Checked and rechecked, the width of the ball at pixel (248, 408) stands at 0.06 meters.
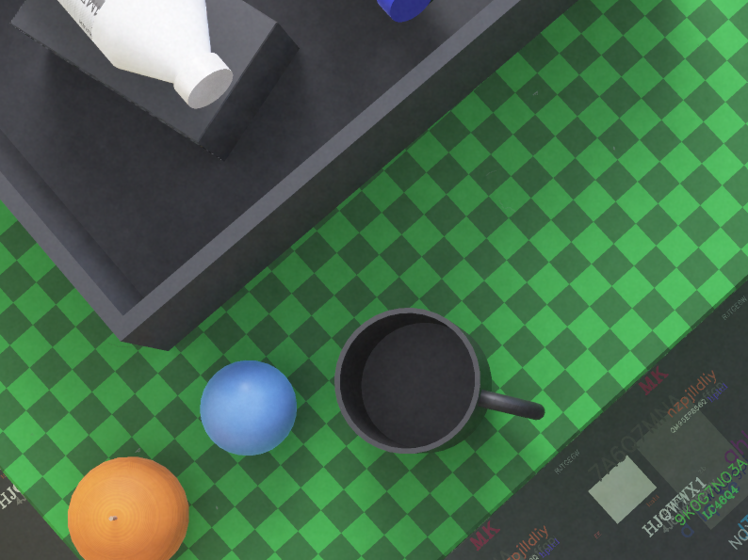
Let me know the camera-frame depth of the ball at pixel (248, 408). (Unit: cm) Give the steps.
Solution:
Actual size ~ 6.0 cm, as given
Opposite edges: (201, 408), (296, 408)
Size in the image = 296 - 201 = 95 px
Focal length ~ 2090 px
Depth = focal length * actual size / size in the image = 2090 * 6.0 / 95 = 132.0 cm
